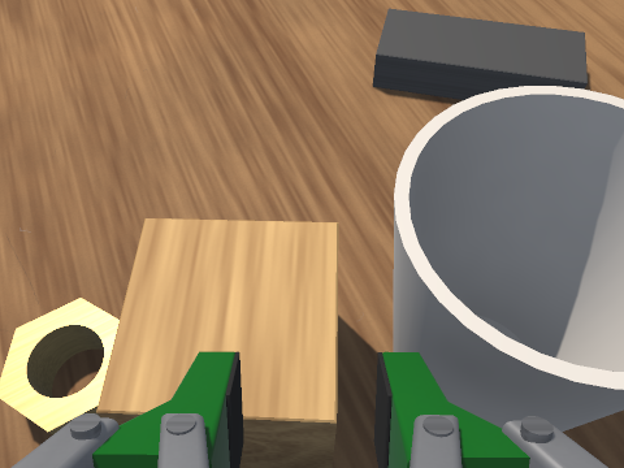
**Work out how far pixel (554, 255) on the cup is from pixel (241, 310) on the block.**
0.093 metres

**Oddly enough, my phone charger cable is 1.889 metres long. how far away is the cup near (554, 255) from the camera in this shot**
0.163 metres

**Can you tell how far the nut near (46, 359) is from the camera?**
0.182 metres

